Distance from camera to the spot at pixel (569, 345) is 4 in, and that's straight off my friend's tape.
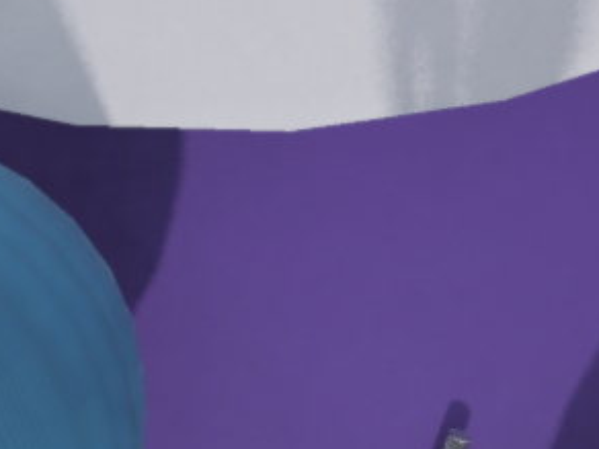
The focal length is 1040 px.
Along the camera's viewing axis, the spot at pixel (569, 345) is 4 in out.
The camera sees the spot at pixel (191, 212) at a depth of 4 in.
